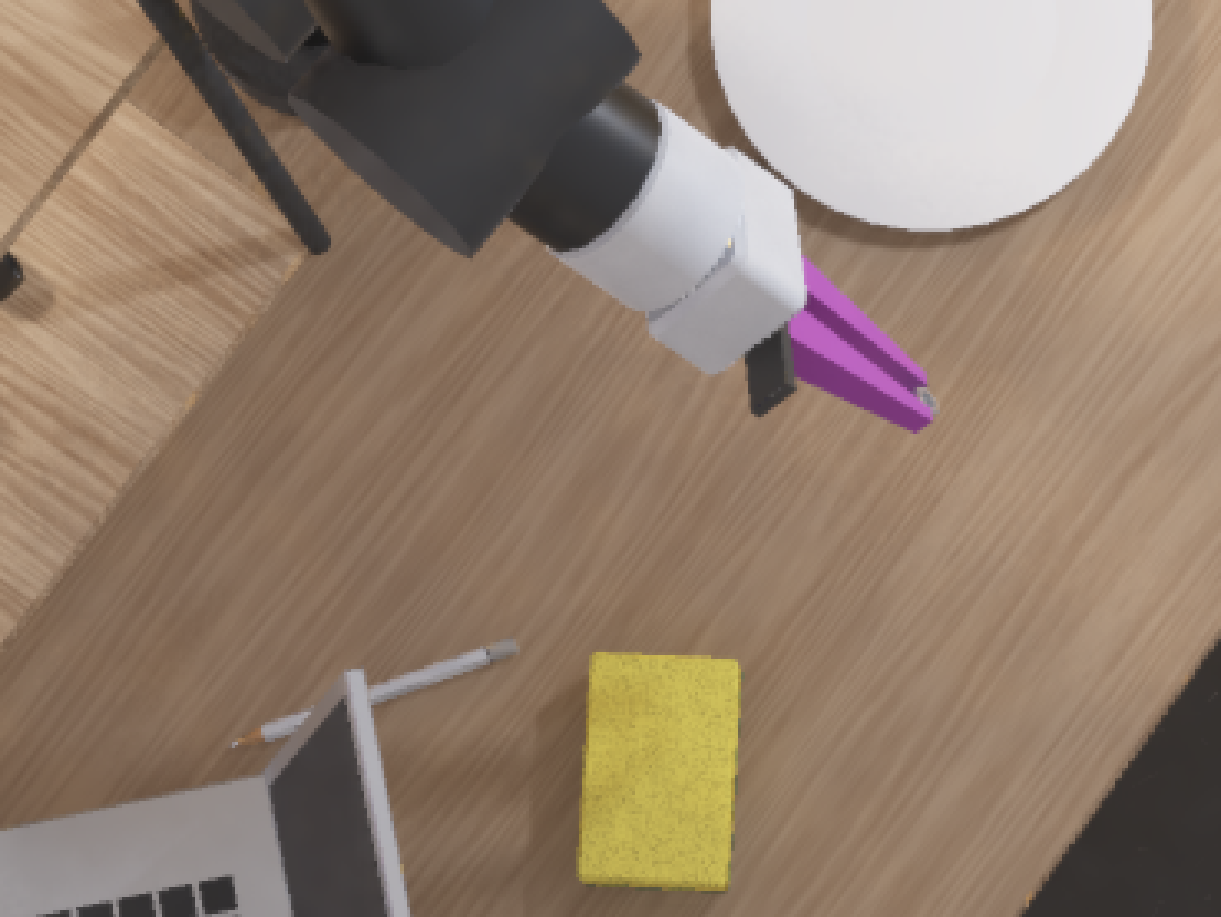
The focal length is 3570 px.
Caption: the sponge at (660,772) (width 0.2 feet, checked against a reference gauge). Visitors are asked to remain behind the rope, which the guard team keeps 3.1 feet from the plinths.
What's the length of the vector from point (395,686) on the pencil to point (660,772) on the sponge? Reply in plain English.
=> I get 0.4 feet.
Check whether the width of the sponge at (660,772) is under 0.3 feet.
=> Yes.
